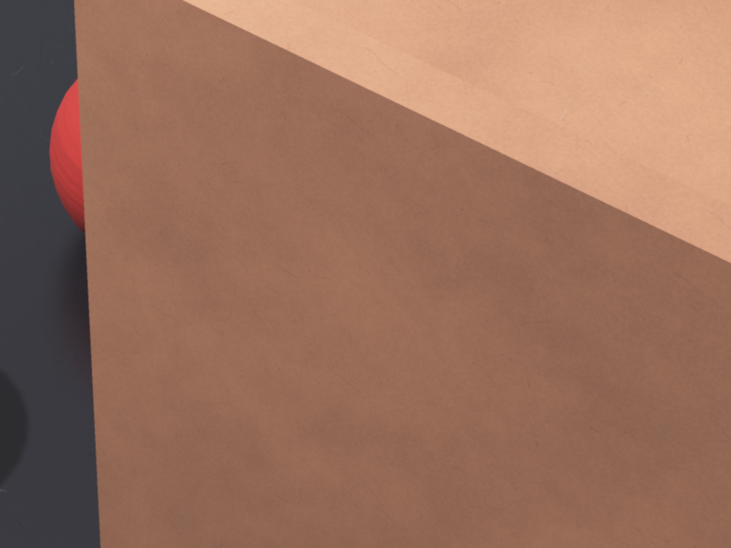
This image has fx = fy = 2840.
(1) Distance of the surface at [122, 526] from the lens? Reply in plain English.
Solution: Somewhere near 0.719 m.
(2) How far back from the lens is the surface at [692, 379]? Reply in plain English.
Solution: The surface at [692, 379] sits about 0.558 m away.
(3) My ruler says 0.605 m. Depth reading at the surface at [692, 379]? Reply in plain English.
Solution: That's 0.605 m.
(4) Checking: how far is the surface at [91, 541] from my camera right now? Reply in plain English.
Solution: The depth is 0.963 m.
